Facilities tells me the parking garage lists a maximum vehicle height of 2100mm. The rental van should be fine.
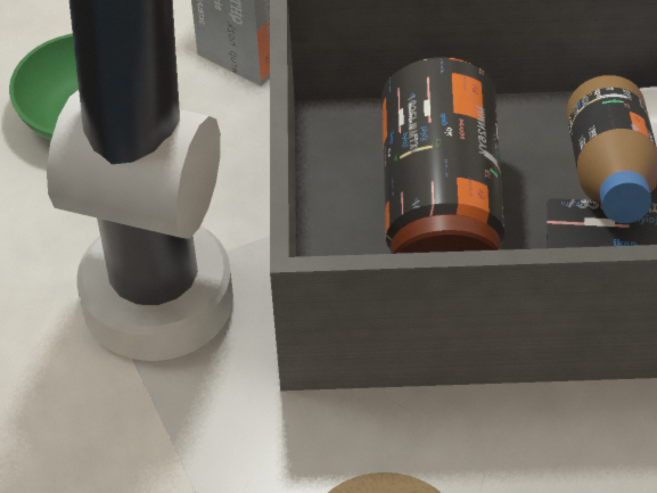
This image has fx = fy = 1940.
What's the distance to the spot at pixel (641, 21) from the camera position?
1327mm
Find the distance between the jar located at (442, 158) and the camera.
1215mm
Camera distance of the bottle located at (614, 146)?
1194mm
